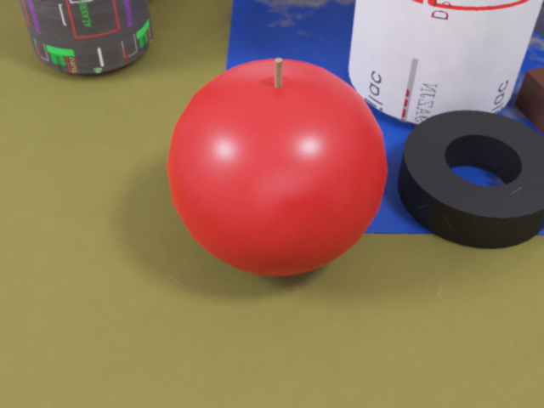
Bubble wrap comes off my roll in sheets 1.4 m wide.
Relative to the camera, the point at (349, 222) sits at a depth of 0.22 m.
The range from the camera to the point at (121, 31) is 0.331 m.
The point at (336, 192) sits 0.212 m from the camera.
